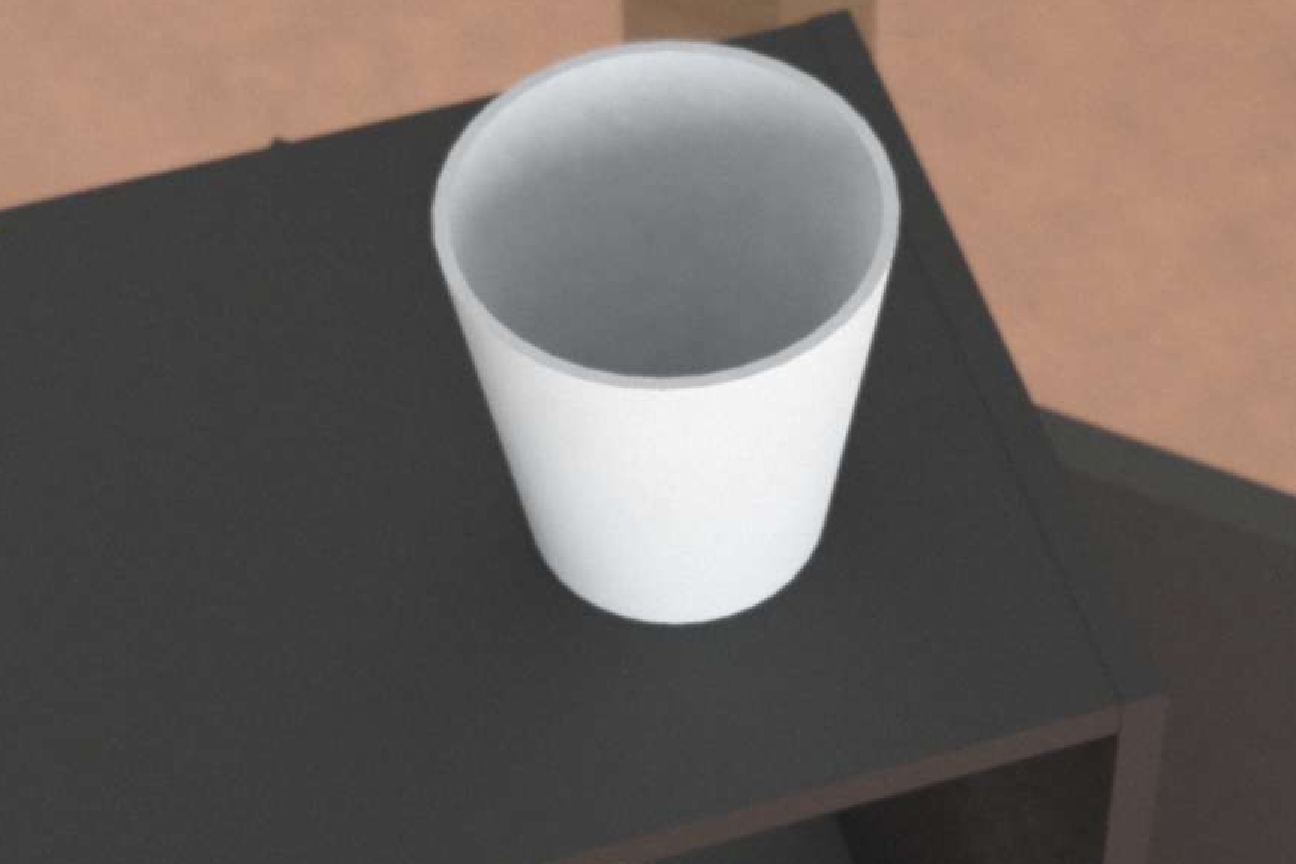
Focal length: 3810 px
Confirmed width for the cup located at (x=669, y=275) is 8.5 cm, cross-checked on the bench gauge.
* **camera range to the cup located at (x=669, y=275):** 81.4 cm.
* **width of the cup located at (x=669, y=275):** 8.5 cm.
